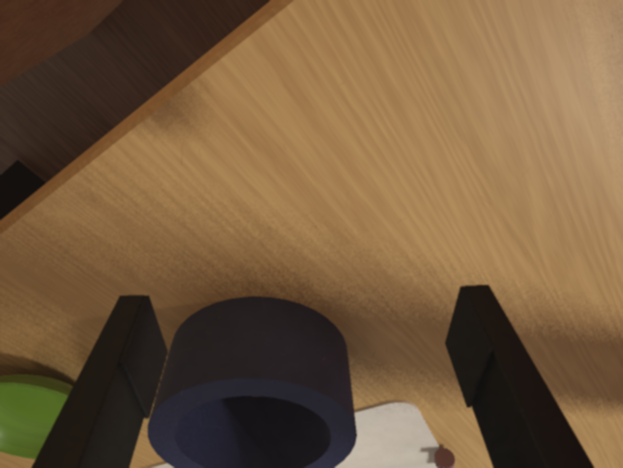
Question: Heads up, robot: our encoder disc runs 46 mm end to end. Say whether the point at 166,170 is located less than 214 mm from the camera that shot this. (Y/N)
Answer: Y.

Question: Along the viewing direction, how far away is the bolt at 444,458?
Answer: 307 mm.

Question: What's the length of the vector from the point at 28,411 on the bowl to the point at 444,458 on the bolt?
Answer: 278 mm.

